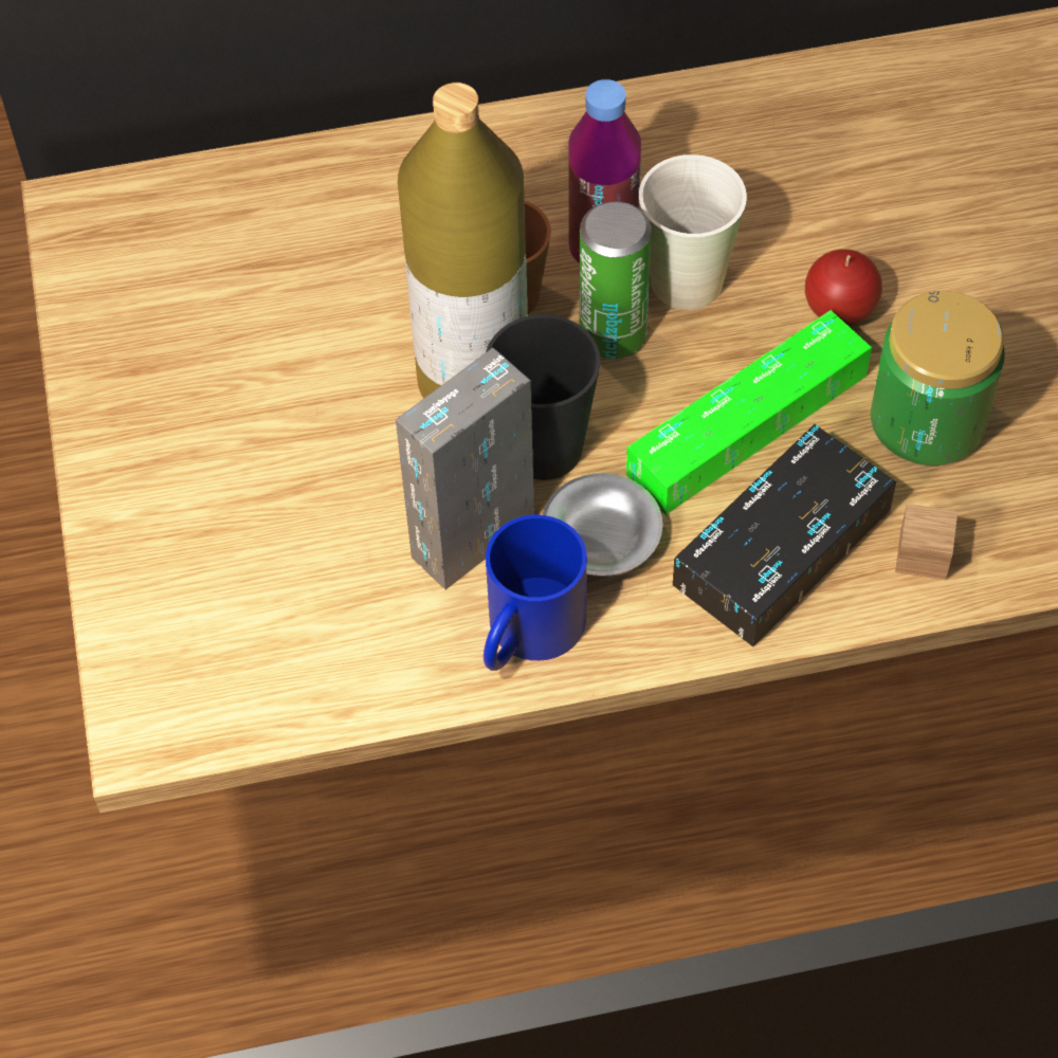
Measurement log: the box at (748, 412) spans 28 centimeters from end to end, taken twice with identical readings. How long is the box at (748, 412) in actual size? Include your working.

Real span = 28.0 cm (given)
No estimate is needed, so the answer is 28.0 cm.
